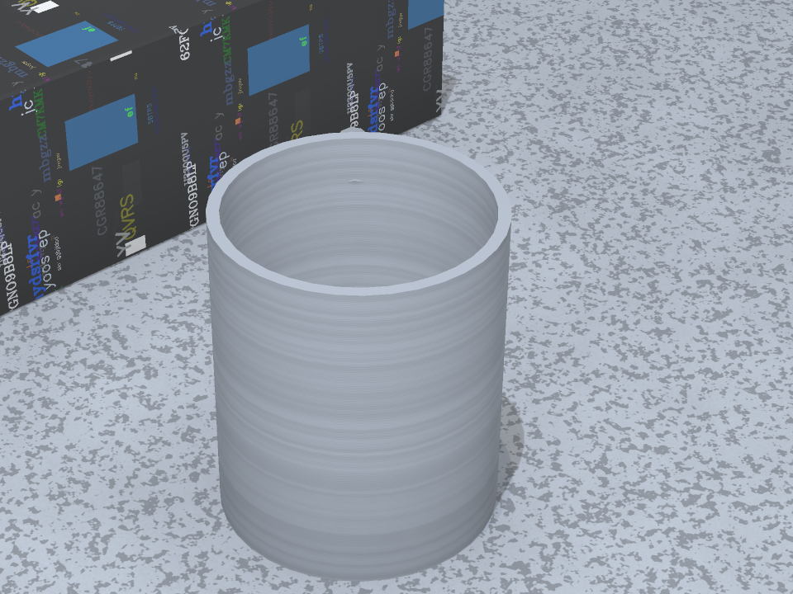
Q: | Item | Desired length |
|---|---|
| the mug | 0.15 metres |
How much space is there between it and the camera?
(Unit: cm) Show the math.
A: Actual span: about 10.8 cm
Edge pixels: (358, 128), (358, 581)
Apparent span = 581 - 128 = 453 px
Focal length: about 1980 px
Distance = focal length * actual span / apparent span = 1980 * 10.8 / 453 = 47.2 cm
